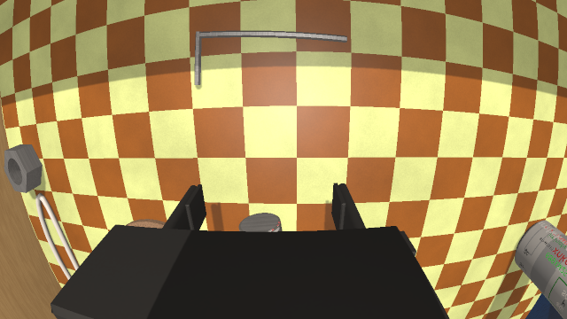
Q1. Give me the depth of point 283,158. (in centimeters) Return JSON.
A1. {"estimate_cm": 16.3}

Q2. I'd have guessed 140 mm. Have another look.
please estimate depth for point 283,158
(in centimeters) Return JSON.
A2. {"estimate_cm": 16.3}

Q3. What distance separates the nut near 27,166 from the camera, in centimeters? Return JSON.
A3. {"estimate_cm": 15.5}

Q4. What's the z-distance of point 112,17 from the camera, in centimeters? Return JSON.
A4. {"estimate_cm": 13.6}

